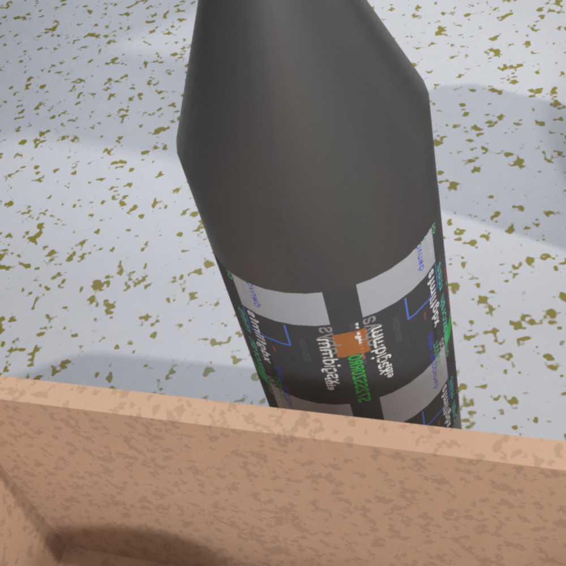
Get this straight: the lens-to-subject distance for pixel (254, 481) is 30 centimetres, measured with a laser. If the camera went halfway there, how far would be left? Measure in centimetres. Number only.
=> 15
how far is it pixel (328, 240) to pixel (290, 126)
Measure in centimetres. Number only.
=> 3.6
